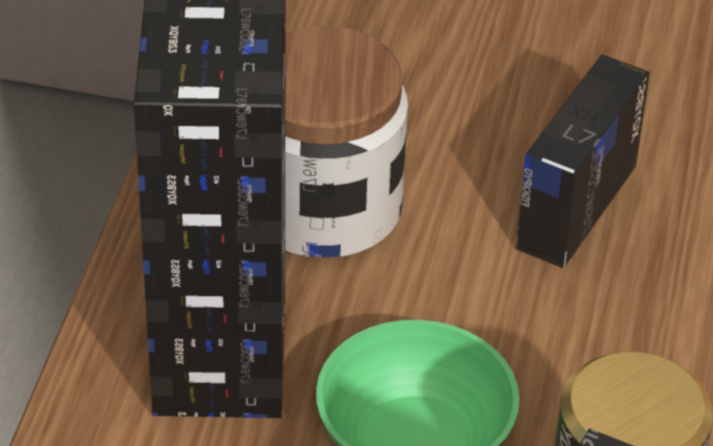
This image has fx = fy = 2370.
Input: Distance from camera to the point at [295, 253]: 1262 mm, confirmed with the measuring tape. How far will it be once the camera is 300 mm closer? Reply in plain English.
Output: It works out to 962 mm.
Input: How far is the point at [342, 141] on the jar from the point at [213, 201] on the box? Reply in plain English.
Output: The point at [342, 141] on the jar and the point at [213, 201] on the box are 142 mm apart.
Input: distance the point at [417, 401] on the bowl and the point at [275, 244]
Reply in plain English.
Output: The direct distance between the point at [417, 401] on the bowl and the point at [275, 244] works out to 140 mm.
